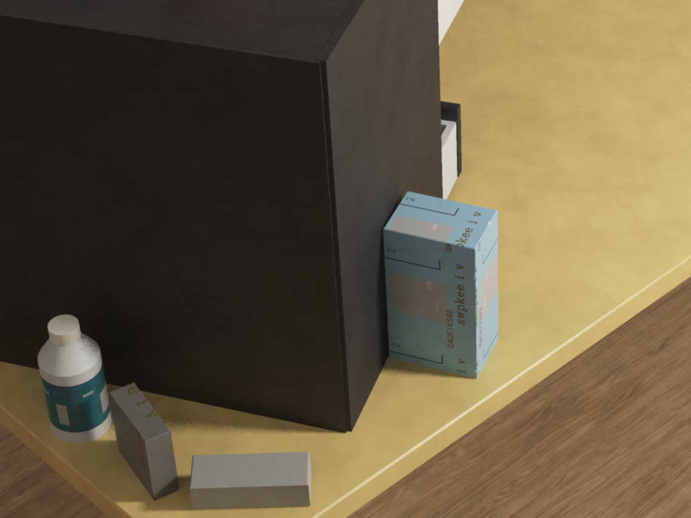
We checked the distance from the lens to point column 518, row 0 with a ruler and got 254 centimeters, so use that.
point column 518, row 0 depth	254 centimeters
